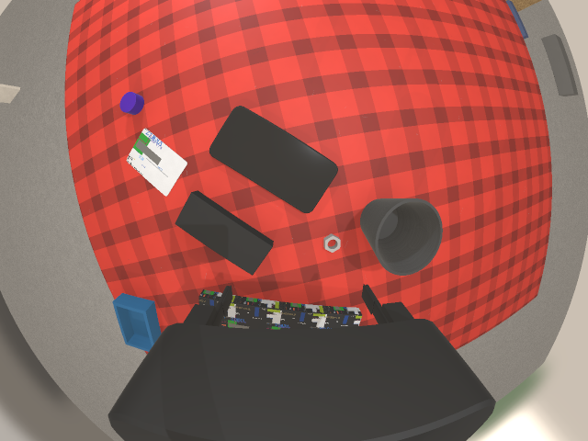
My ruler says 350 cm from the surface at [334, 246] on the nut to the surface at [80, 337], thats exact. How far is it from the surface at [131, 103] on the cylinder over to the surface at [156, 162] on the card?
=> 11.4 cm
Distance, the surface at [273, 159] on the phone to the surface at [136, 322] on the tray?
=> 45.3 cm
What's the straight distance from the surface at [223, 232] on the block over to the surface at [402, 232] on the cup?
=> 28.2 cm
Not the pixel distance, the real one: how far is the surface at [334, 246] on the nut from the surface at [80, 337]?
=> 350 cm
